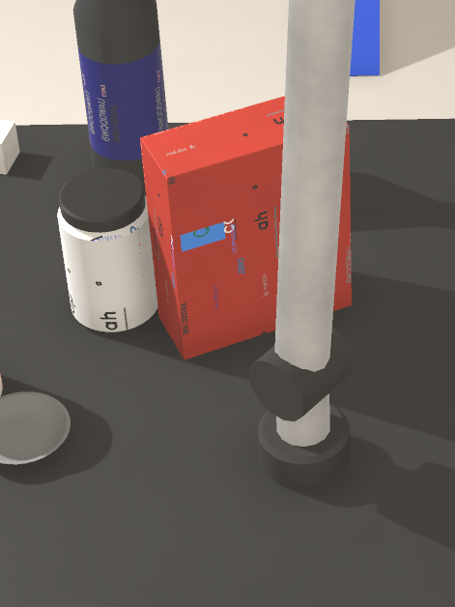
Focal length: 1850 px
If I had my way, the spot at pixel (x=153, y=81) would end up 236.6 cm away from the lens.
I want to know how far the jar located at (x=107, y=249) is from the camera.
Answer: 155.5 cm
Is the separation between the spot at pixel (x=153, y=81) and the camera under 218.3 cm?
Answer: yes
